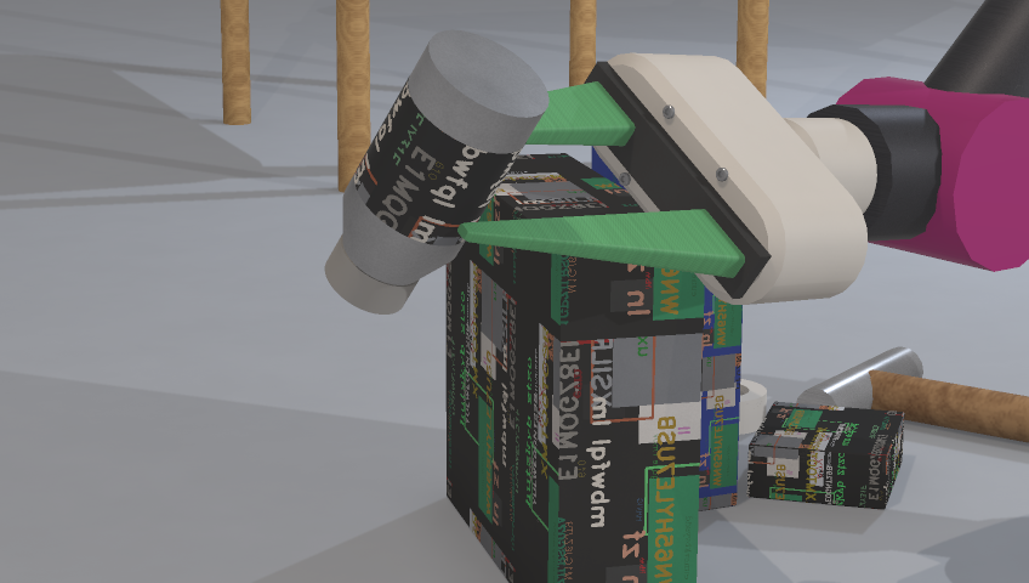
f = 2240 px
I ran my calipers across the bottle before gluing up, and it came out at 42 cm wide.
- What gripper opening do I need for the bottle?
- About 42 millimeters, going by the photo. Is 42 cm a typo?
